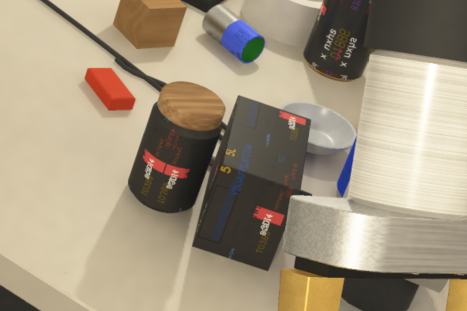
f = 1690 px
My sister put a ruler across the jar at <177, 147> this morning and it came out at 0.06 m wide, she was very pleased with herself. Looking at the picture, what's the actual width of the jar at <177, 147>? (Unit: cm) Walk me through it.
True size = 6.0 cm, as given
No estimate is needed, so the answer is 6.0 cm.
